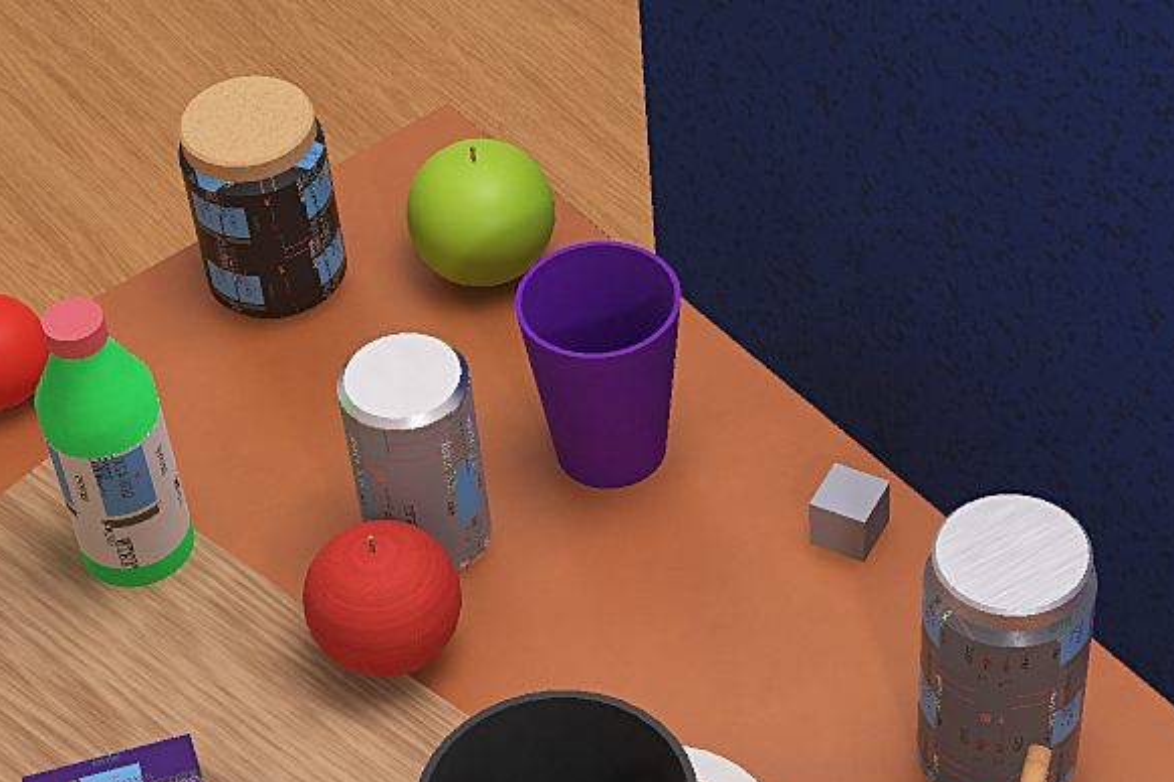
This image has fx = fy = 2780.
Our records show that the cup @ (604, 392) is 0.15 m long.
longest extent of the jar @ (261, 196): 0.15 m
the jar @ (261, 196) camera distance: 1.75 m
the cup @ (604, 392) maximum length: 0.15 m
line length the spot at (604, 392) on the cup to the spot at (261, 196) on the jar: 0.27 m
